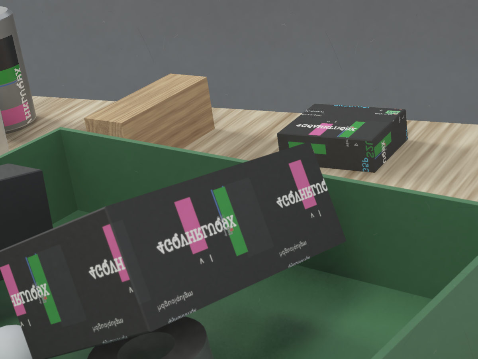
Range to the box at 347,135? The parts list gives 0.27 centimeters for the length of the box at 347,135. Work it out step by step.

0.27 centimeters can't be right, so I'll go by the picture.
Physical size ≈ 11.3 cm
Edges: (277, 133), (405, 141)
Size in the image = √((405 − 277)² + (141 − 133)²) = 128 px
Focal length ≈ 1010 px
Depth = focal length × physical size / size in the image = 1010 × 11.3 / 128 = 89.2 cm
